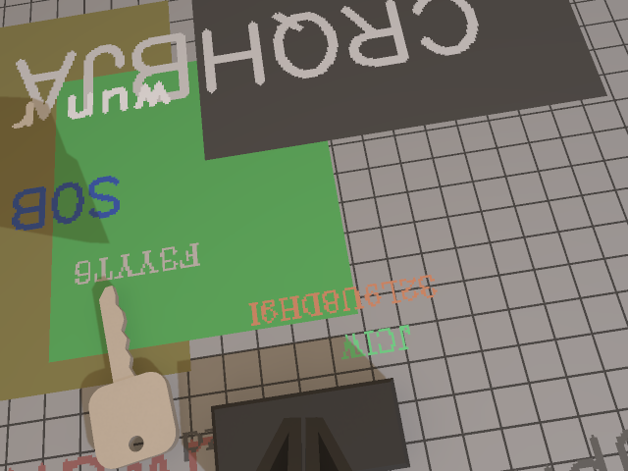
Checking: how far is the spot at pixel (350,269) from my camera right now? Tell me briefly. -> About 165mm.
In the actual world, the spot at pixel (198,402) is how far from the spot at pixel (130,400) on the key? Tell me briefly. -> Close to 18mm.
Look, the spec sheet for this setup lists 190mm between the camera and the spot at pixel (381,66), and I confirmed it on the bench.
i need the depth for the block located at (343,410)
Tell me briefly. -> 140mm from the camera.
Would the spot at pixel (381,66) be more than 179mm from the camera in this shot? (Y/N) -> Y
